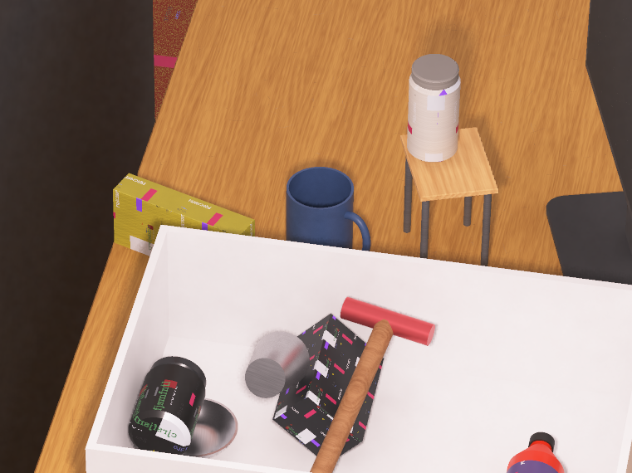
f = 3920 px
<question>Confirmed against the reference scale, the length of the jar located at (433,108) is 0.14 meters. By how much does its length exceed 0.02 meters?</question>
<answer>Going by the figure you gave, it's 0.12 meters.</answer>
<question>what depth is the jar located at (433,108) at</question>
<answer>The camera is 4.9 meters from the jar located at (433,108).</answer>
